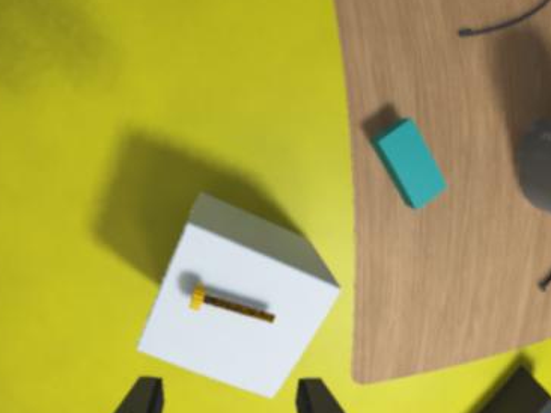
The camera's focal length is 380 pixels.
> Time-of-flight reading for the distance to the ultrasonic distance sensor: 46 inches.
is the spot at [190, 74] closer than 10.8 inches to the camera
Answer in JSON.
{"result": true}
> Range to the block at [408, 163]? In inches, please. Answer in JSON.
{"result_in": 9.1}
